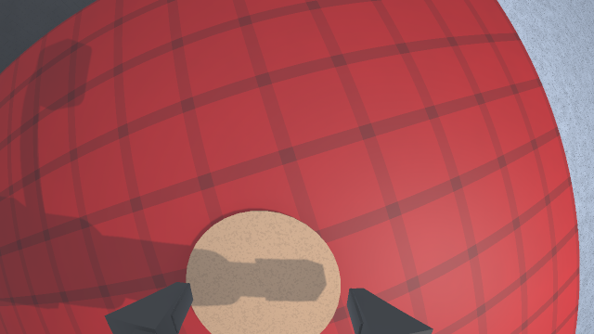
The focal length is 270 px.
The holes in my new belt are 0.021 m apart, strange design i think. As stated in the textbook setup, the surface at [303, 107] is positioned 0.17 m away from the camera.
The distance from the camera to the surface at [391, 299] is 0.156 m.
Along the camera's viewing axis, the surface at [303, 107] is 0.17 m out.
